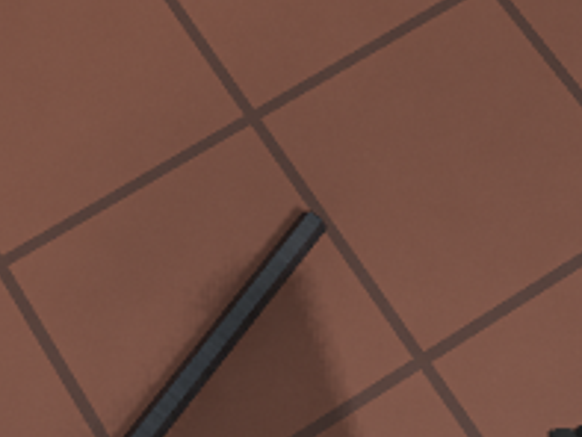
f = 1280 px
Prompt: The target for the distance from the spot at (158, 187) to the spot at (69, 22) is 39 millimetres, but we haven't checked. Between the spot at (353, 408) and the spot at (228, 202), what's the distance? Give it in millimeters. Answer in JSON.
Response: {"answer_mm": 28}

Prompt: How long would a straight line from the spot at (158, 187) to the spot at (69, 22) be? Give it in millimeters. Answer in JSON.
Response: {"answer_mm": 25}

